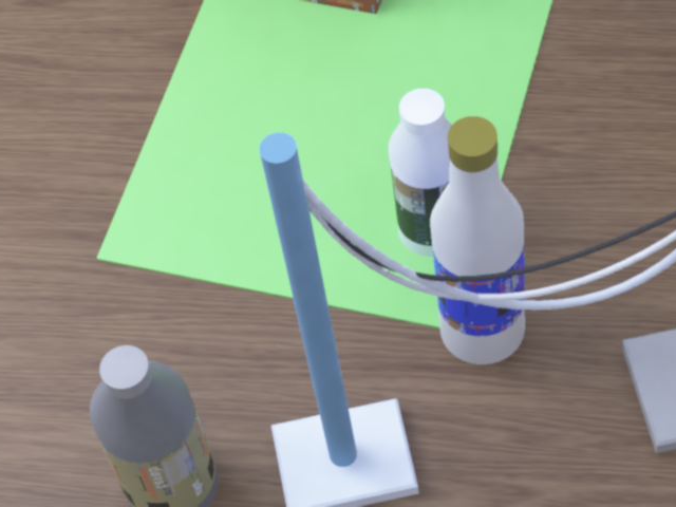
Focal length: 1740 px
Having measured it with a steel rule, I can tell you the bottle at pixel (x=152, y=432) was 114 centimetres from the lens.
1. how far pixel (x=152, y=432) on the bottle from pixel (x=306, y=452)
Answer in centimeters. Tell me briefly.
15 centimetres
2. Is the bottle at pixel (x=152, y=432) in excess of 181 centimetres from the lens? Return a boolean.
False
